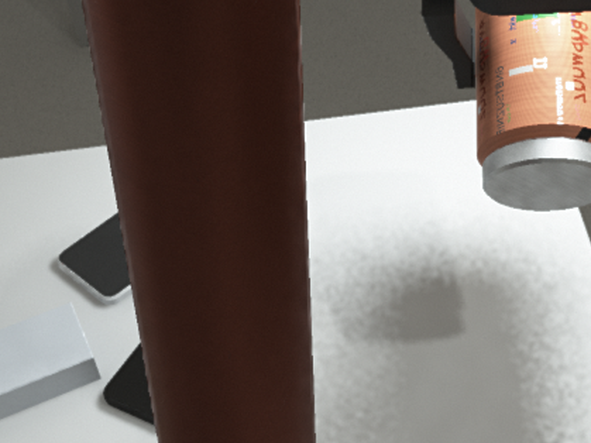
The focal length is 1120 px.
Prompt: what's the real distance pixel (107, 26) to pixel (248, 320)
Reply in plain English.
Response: Roughly 0.116 meters.

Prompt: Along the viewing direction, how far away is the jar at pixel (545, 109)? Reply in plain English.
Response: Maybe 0.589 meters.

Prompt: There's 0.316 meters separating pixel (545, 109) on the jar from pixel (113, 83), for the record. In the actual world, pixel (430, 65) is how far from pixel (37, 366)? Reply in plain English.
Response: I get 1.575 meters.

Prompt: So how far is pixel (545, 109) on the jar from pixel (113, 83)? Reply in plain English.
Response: It comes to 0.316 meters.

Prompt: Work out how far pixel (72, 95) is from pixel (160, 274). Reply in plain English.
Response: It comes to 1.945 meters.

